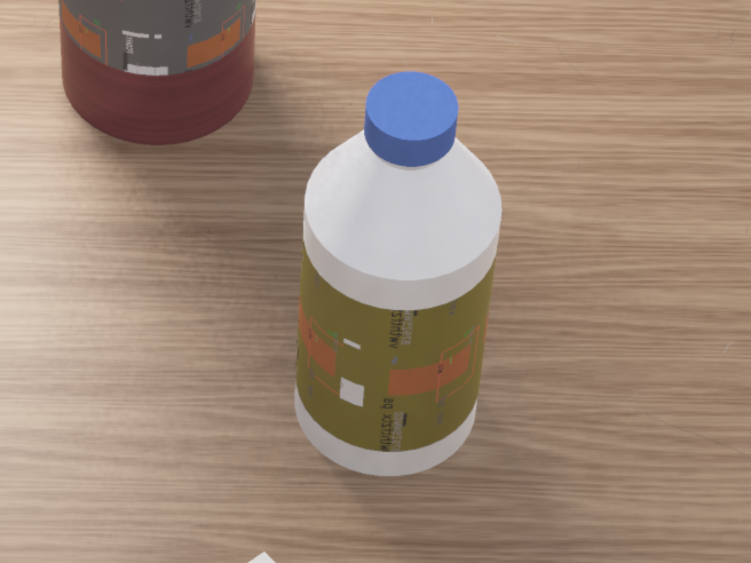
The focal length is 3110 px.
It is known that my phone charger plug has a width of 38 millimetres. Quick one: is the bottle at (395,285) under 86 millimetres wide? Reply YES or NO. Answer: YES.
